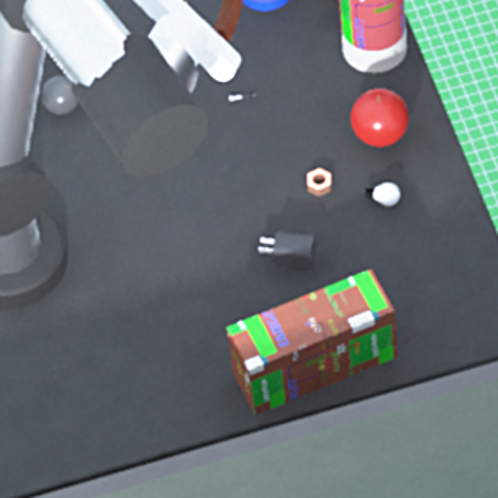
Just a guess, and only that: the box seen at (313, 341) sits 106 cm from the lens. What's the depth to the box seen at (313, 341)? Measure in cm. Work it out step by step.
Real span: about 18.6 cm
Endpoints: (235, 373), (393, 309)
Span in pixels = sqrt((393 - 235)^2 + (373 - 309)^2) = 170 px
Focal length: about 3100 px
Depth = focal length * real span / span in pixels = 3100 * 18.6 / 170 = 339.2 cm
